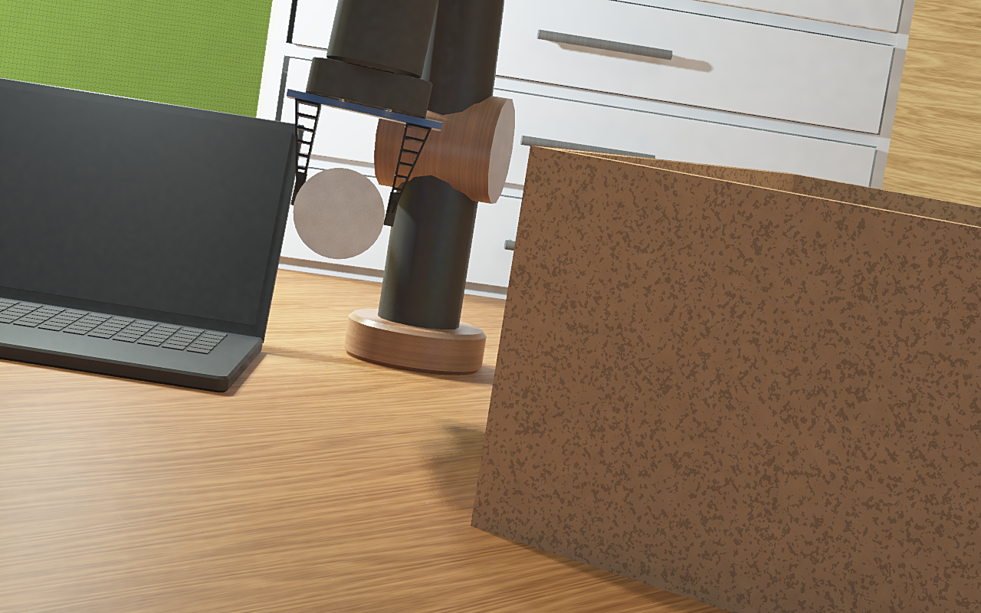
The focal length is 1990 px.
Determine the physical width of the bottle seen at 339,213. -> around 6 cm
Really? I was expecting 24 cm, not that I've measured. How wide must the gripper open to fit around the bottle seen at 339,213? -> around 6 cm
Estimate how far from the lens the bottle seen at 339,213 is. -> around 130 cm
